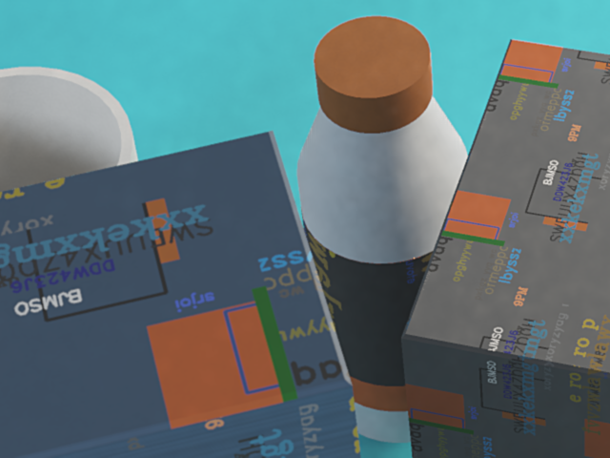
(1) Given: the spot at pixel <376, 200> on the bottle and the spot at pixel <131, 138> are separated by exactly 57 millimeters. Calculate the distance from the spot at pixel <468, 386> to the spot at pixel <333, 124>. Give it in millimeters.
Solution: approximately 91 millimeters
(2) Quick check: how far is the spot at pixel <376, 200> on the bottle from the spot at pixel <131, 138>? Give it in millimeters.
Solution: 57 millimeters
